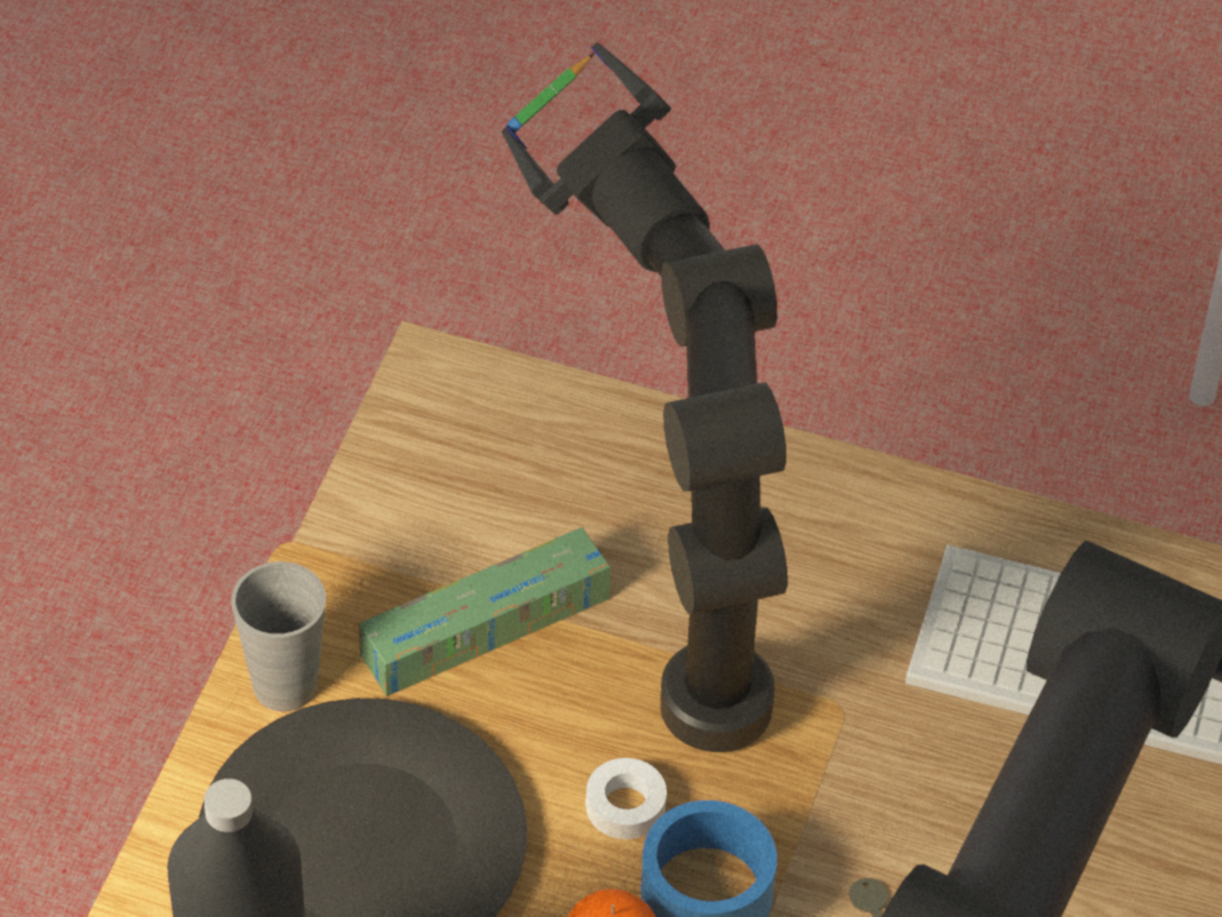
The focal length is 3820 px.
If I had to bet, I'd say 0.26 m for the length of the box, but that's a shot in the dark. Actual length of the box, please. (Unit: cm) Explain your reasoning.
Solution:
Distance ≈ 288.1 cm
Edge pixels: (365, 663), (605, 559)
Size in pixels = √((605 - 365)² + (663 - 559)²) = 262 px
Actual size = distance × size in pixels / focal length = 288.1 × 262 / 3820 = 19.8 cm
